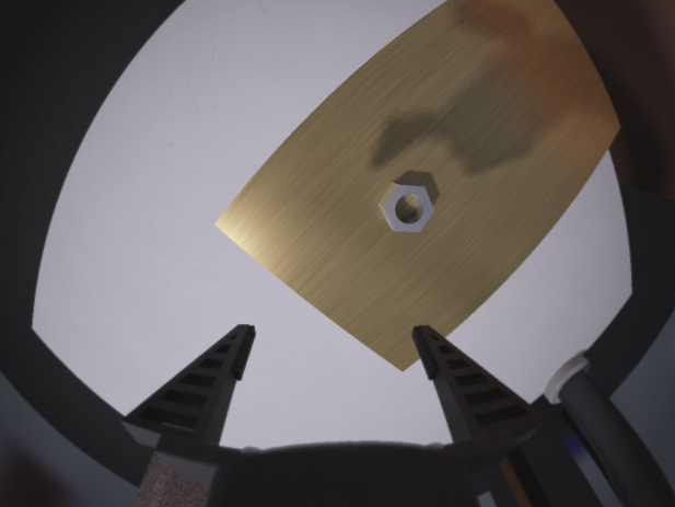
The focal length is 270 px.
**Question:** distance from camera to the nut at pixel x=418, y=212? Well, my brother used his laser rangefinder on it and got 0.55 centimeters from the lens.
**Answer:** 0.55 centimeters can't be right. It looks like about 18.9 centimeters.

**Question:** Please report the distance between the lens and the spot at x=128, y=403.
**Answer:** ~26 centimeters

